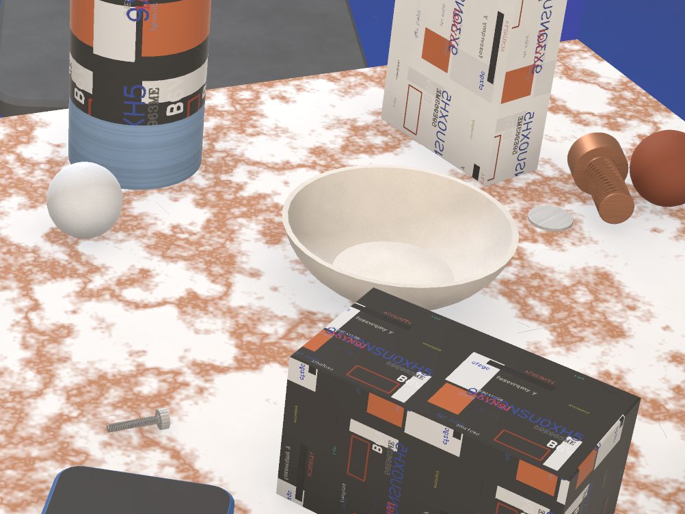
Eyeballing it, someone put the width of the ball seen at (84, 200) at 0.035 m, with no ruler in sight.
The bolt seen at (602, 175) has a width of 0.029 m.
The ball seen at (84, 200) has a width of 0.039 m.
